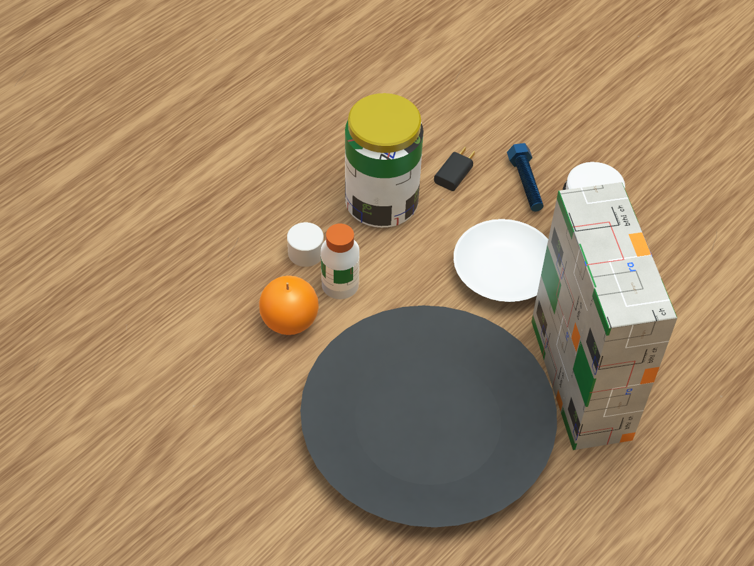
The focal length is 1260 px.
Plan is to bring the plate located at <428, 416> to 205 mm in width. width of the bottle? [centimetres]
4.1 cm
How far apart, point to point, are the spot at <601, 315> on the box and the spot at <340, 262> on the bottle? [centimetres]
33.1 cm
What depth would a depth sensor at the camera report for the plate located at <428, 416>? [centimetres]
132.2 cm
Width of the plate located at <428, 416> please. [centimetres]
26.3 cm
